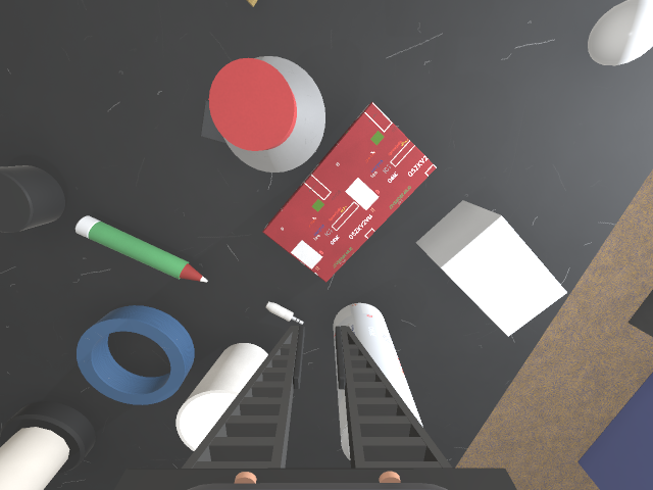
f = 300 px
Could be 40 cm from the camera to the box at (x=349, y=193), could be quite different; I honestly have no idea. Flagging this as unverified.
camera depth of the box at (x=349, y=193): 24 cm.
